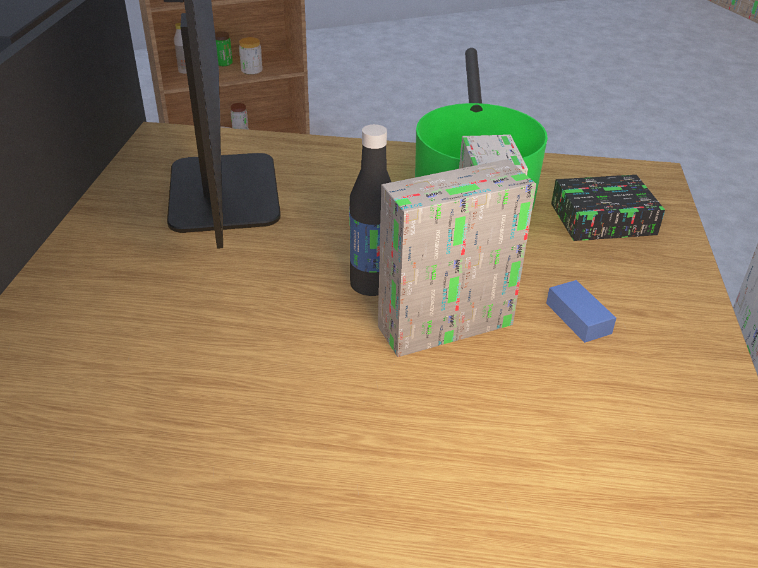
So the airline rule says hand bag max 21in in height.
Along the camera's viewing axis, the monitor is 51in out.
